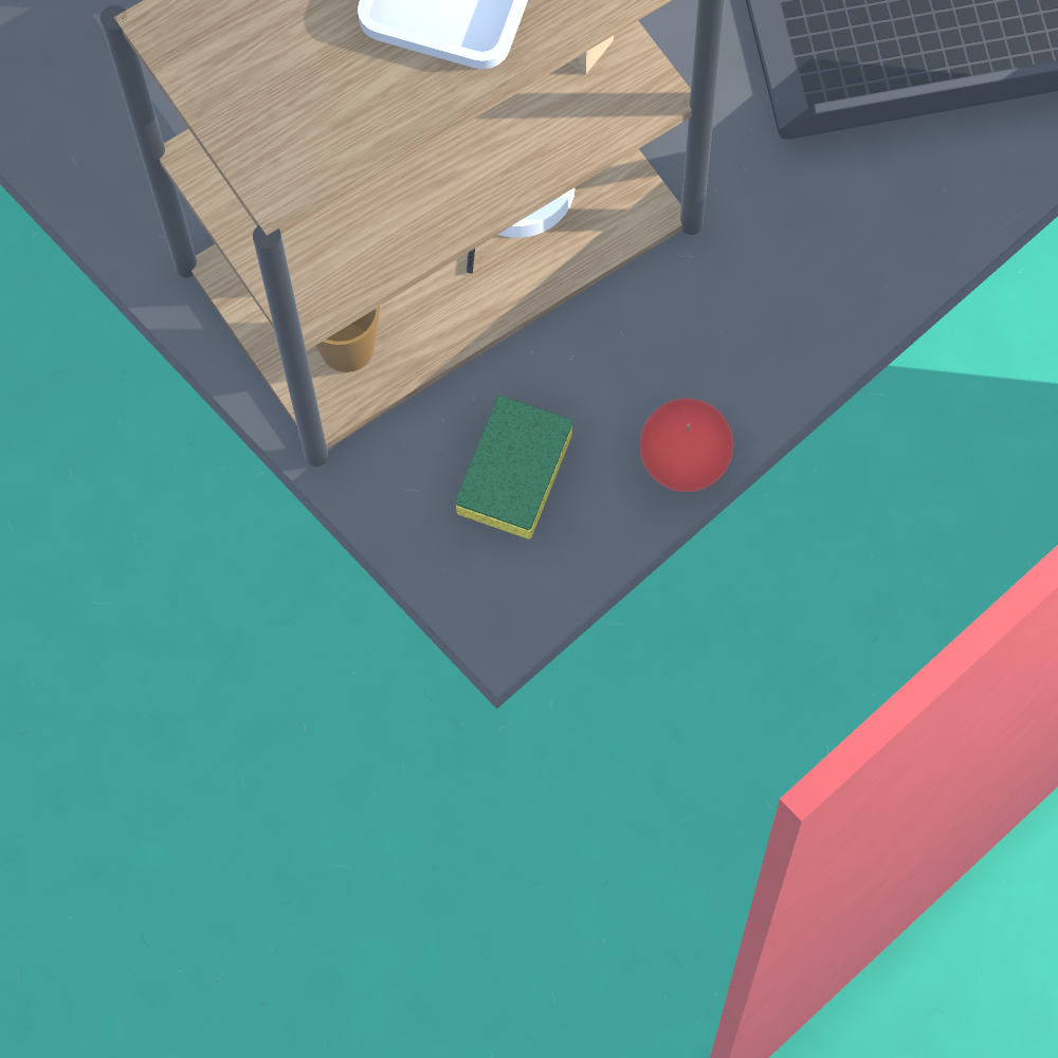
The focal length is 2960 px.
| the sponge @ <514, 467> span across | 0.2 ft |
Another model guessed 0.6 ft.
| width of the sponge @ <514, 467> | 0.2 ft |
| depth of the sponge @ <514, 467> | 8.2 ft |
